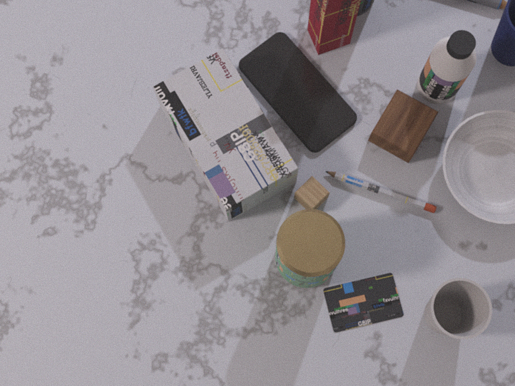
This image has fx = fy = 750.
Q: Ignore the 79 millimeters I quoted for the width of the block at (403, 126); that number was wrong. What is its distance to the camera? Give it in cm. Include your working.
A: Actual size ~ 5.8 cm
Edges: (382, 114), (423, 138)
Size in pixels = sqrt((423 - 382)**2 + (138 - 114)**2) = 48 px
Depth = focal length * actual size / size in pixels = 750 * 5.8 / 48 = 90.6 cm
